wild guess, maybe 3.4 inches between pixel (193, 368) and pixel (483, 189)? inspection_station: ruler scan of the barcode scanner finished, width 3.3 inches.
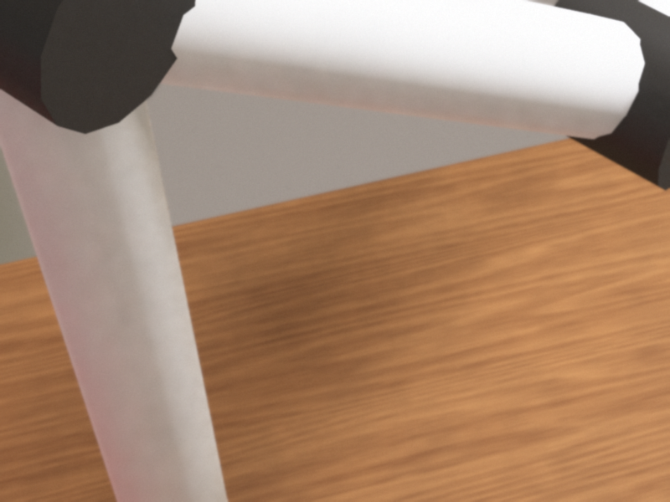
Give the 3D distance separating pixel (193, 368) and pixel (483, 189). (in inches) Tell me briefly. approx 18.2 inches
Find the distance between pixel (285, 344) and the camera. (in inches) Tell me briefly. Its depth is about 37.6 inches.
